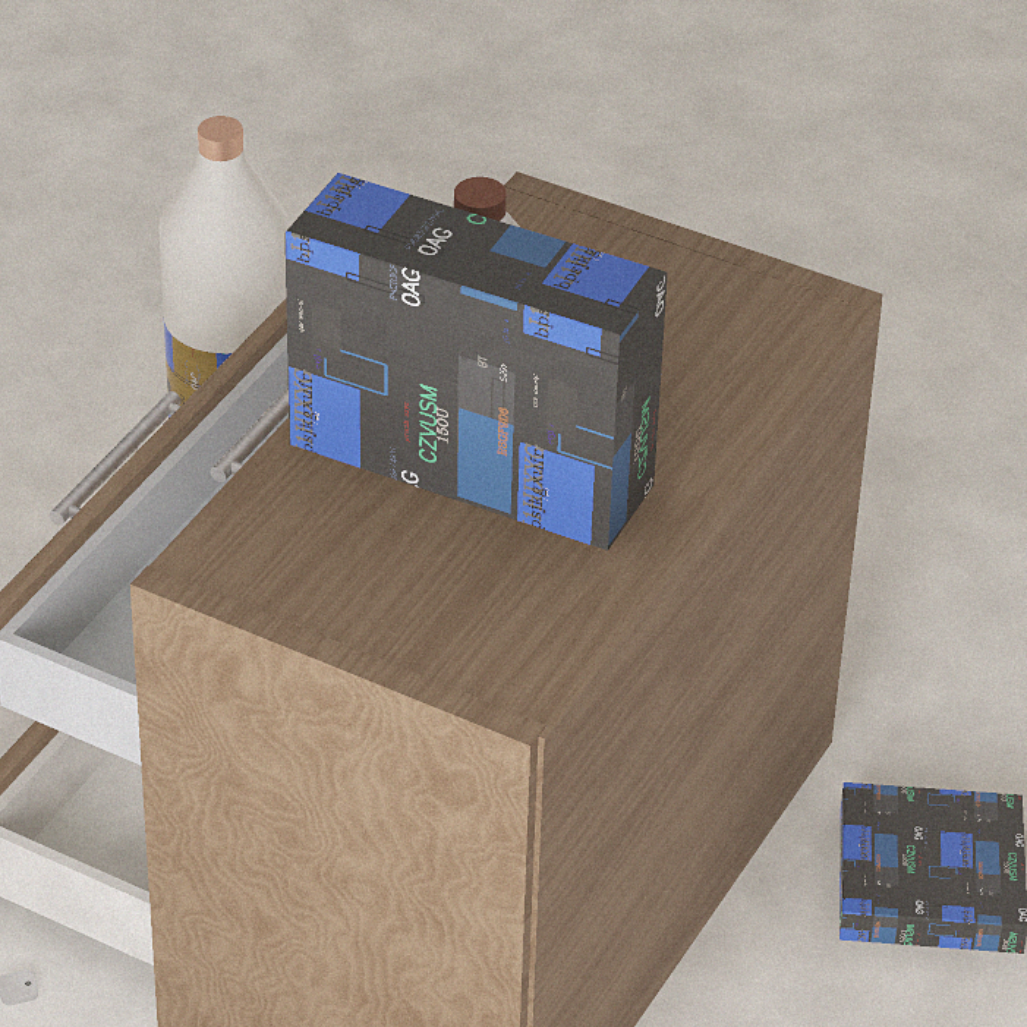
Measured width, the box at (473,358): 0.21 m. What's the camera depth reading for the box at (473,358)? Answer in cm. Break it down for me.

Real size ~ 21.0 cm (your figure)
Edge pixels: (287, 305), (656, 416)
Size in the image = sqrt((656 - 287)**2 + (416 - 305)**2) = 385 px
Focal length ~ 3660 px
Depth = focal length * real size / size in the image = 3660 * 21.0 / 385 = 199.6 cm
